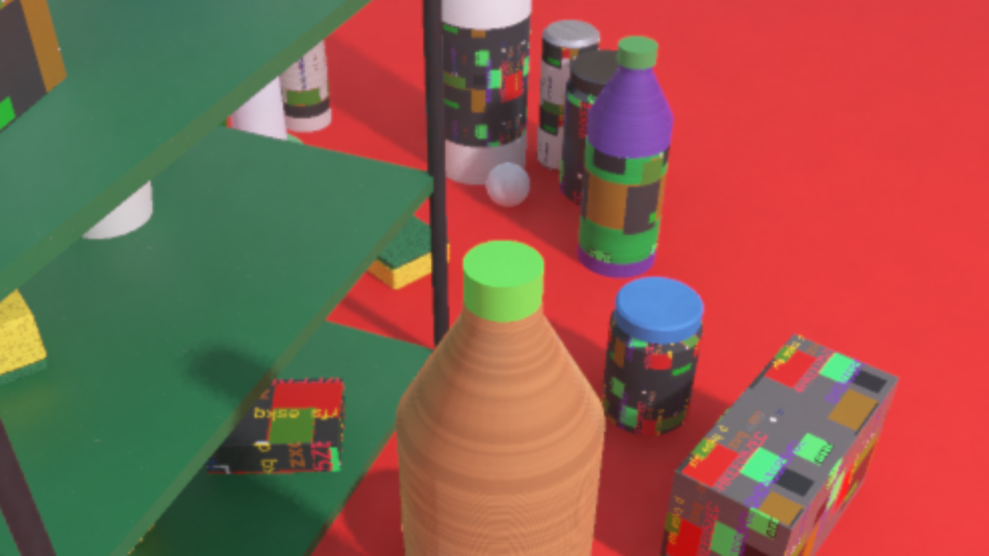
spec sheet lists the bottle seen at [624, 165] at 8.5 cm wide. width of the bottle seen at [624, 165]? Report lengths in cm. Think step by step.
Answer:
True size ~ 8.5 cm (your figure)
No estimate is needed, so the answer is 8.5 cm.
